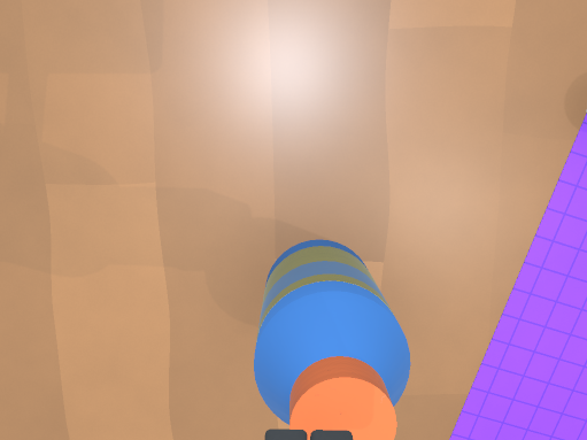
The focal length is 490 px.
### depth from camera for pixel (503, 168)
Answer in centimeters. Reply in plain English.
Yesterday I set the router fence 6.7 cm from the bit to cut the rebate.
Pixel (503, 168) has a depth from the camera of 24.3 cm.

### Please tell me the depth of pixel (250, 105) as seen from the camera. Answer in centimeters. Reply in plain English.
In camera coordinates, pixel (250, 105) has a depth of 23.7 cm.

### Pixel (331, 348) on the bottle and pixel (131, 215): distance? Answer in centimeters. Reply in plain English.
The segment joining pixel (331, 348) on the bottle and pixel (131, 215) has a length of 14 cm.

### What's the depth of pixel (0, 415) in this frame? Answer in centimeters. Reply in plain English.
Pixel (0, 415) is at a depth of 26.4 cm.

